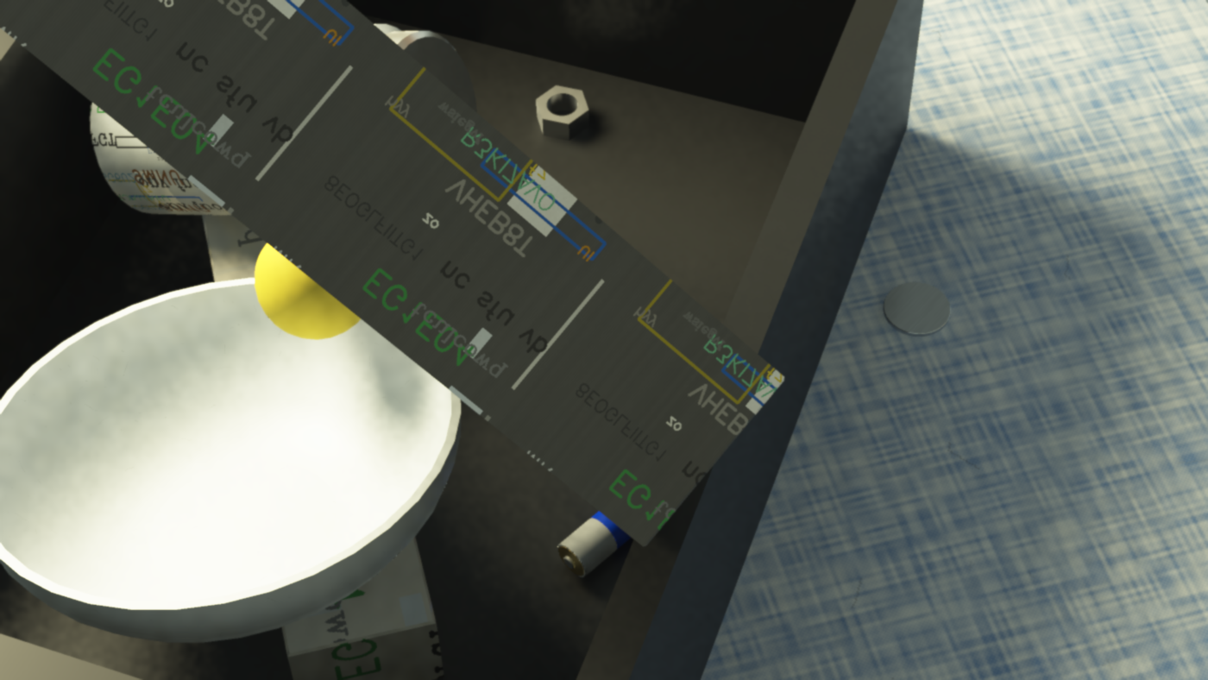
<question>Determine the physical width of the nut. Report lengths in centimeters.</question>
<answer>2.1 cm</answer>
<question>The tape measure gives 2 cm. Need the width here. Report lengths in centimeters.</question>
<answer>2 cm</answer>
